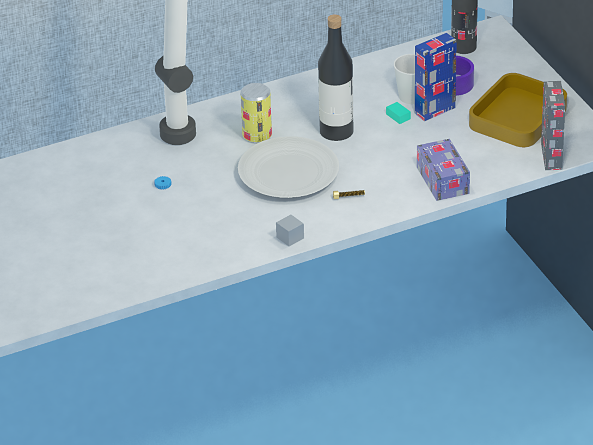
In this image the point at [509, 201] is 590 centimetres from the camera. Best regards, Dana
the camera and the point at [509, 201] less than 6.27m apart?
yes

